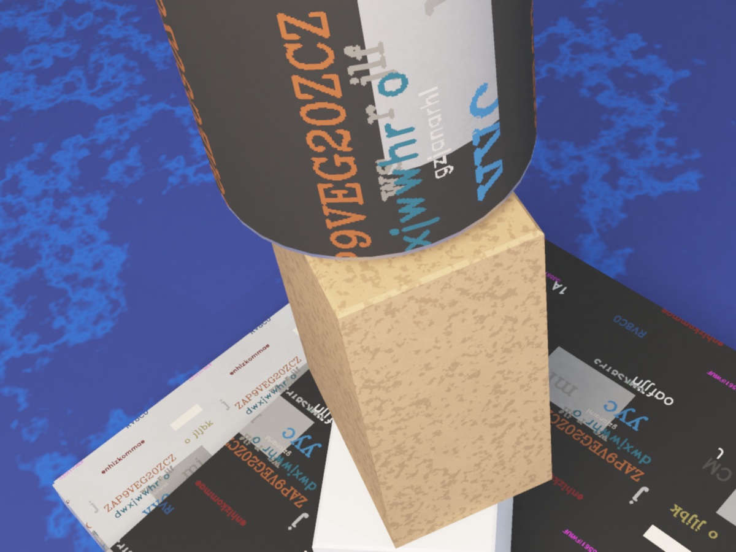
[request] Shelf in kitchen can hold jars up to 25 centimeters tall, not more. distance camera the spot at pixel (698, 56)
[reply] It's roughly 52.2 centimeters from the lens.
